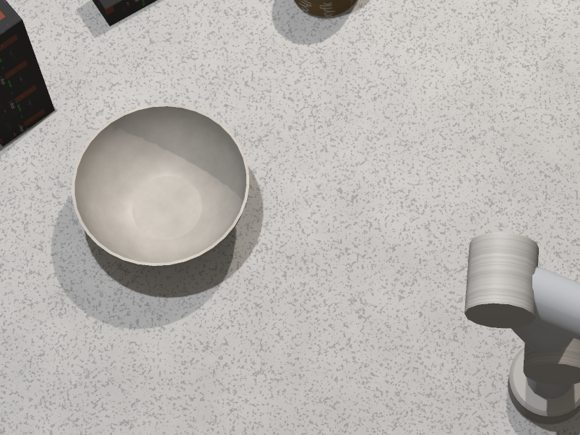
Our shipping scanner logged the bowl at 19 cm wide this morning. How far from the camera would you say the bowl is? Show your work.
Actual size = 19.0 cm (from the question)
Endpoints: (72, 186), (248, 186)
Size in the image = 248 - 72 = 176 px
Focal length: about 1940 px
Distance = focal length * actual size / size in the image = 1940 * 19.0 / 176 = 209.4 cm
